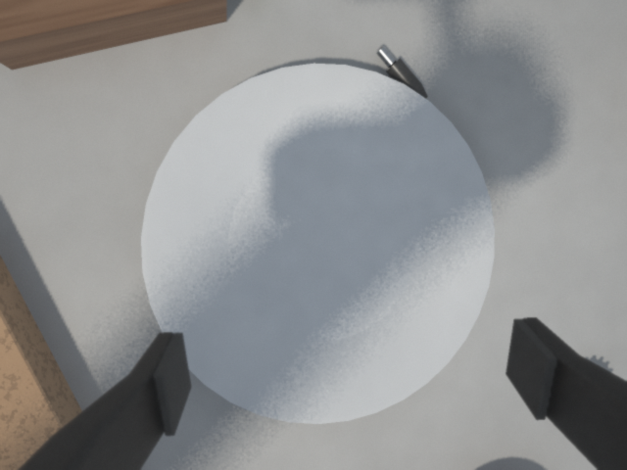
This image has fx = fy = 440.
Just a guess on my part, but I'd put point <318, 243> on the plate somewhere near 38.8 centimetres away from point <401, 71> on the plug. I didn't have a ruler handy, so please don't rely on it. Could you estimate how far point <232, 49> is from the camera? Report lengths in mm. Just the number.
222
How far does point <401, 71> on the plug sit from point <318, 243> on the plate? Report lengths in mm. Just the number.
100
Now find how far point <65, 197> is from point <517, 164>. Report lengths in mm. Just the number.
246
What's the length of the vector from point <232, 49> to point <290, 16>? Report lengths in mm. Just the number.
35
